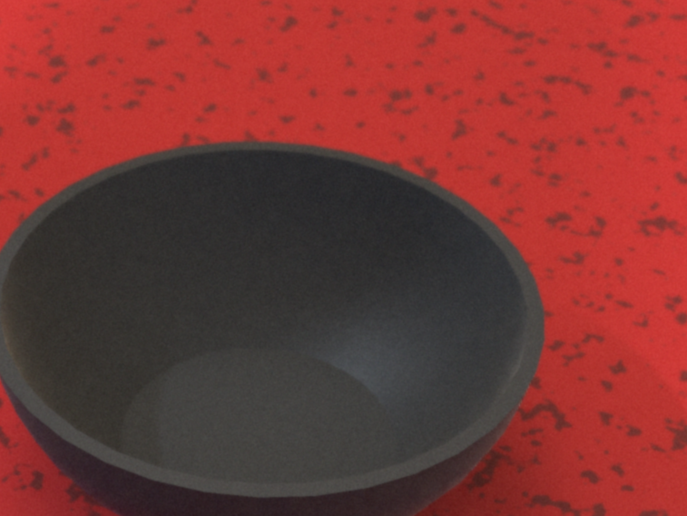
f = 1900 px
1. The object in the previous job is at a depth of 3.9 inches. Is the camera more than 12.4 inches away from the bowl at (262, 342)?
Yes
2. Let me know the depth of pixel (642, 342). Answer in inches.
15.4 inches
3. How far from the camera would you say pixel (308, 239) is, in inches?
14.9 inches
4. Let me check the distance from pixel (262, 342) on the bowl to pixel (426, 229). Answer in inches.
1.6 inches
